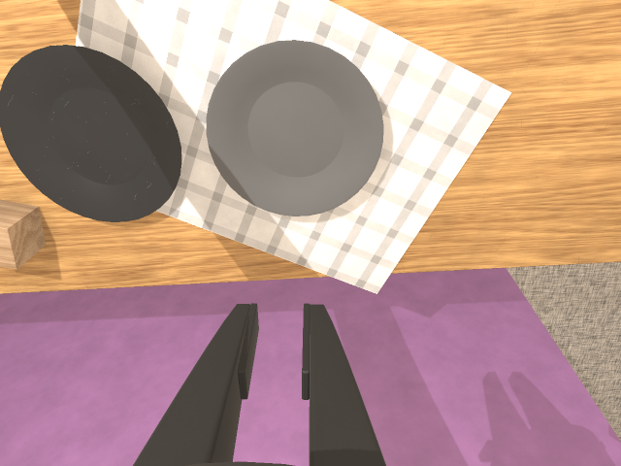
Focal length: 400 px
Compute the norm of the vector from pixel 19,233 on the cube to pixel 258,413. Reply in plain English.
Close to 0.477 meters.
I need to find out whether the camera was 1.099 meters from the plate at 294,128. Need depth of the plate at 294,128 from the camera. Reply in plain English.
The camera is 0.405 meters from the plate at 294,128.
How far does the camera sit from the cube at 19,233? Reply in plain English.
I'd say 0.443 meters.
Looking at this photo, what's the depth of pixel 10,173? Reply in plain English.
Around 0.448 meters.
